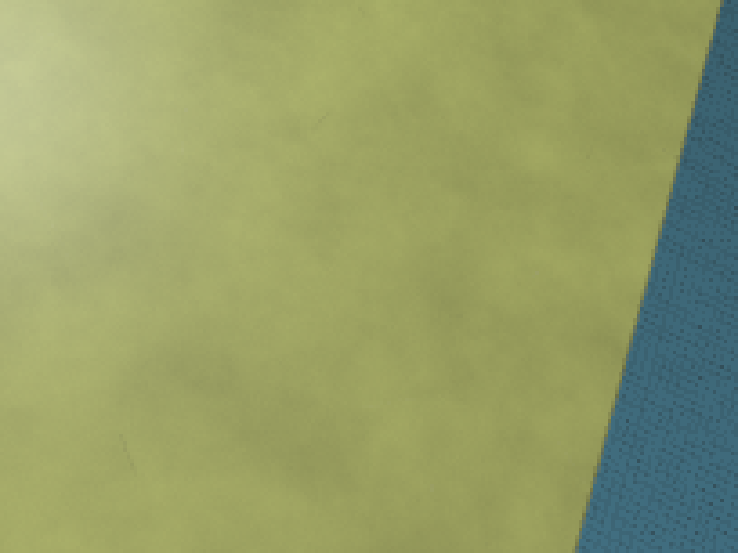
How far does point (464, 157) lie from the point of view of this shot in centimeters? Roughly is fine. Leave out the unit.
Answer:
51
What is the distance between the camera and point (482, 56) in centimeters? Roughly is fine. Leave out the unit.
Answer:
53
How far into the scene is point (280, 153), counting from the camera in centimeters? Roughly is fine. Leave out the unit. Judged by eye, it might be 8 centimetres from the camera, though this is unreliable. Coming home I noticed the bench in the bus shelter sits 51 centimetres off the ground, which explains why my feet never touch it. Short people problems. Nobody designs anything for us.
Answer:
48
